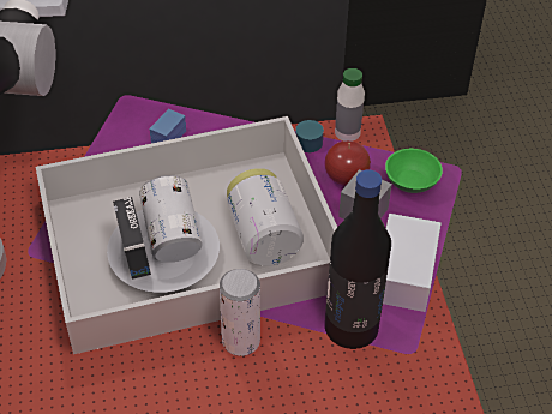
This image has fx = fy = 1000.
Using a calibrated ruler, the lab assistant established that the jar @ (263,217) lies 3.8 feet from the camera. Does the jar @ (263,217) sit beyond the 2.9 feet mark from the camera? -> Yes.
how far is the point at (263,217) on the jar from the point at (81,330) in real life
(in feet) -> Around 0.8 feet.
